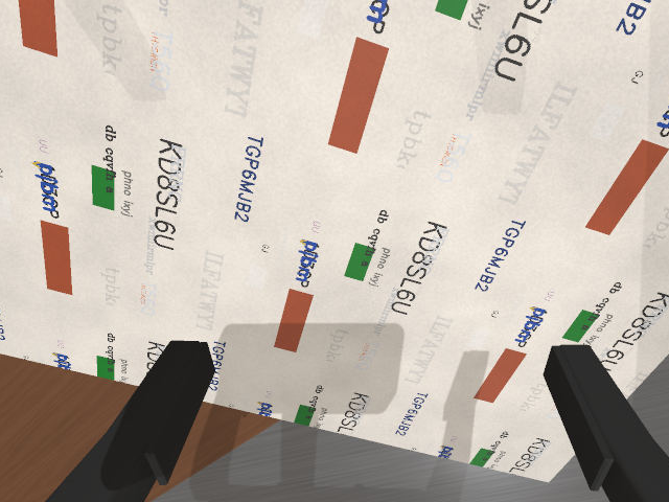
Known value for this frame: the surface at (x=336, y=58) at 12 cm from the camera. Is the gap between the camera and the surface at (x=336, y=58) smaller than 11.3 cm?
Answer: no
